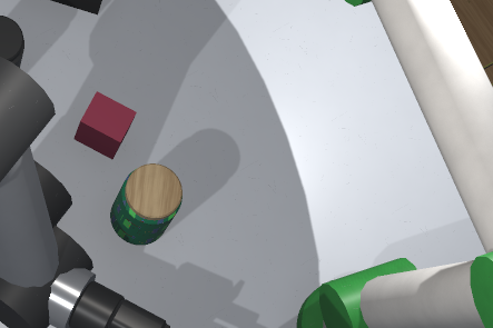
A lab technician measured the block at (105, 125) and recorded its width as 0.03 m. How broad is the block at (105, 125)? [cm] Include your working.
True span: about 3.0 cm (as stated)
No estimate is needed, so the answer is 3.0 cm.
